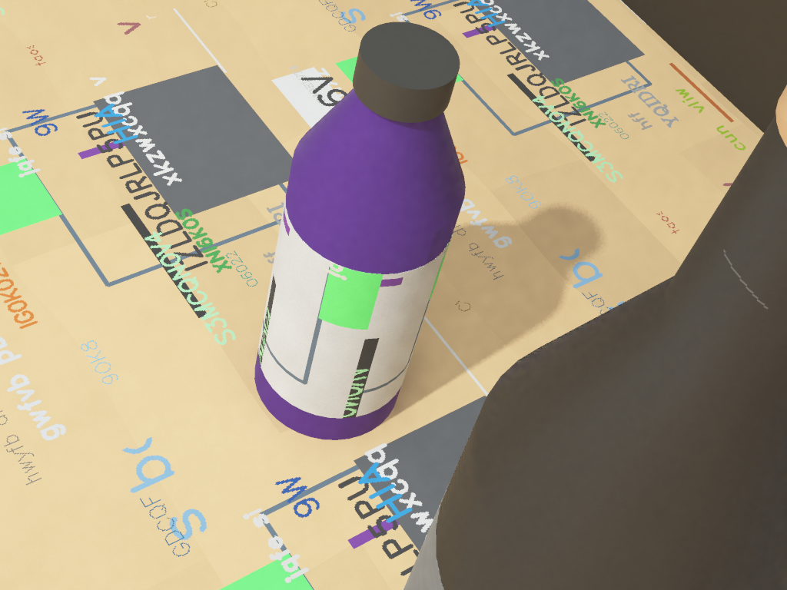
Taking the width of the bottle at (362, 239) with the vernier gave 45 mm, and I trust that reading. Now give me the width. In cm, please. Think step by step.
Physical size ≈ 4.5 cm (given)
There's nothing to calculate: the width is 4.5 cm.
